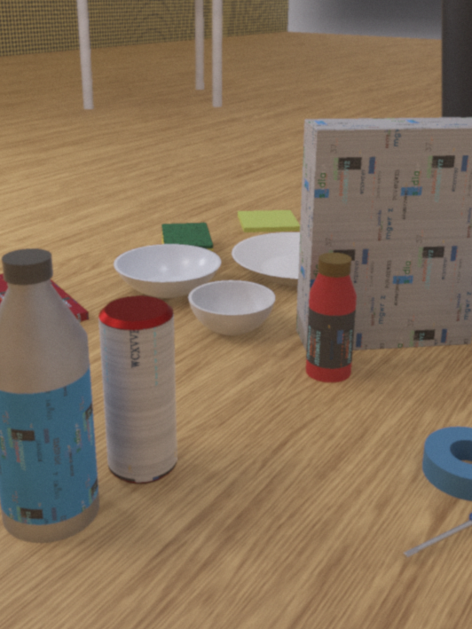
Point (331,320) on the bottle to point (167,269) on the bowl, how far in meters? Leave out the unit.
0.325
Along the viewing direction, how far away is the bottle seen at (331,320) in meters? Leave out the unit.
0.678
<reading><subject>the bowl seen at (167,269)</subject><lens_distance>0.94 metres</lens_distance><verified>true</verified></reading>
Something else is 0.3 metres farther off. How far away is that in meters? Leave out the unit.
1.24
